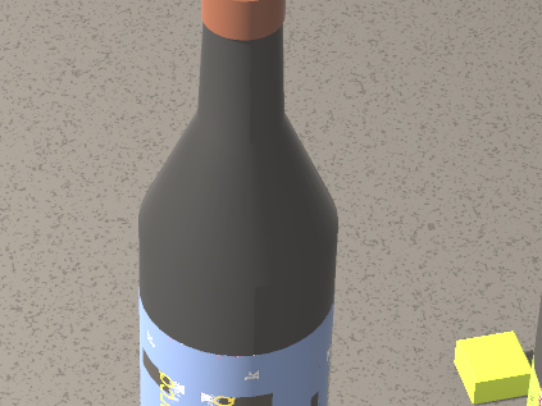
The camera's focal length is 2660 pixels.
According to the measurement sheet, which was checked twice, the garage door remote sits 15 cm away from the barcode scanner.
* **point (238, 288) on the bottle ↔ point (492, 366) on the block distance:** 24.3 cm
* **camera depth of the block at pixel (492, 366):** 119.4 cm
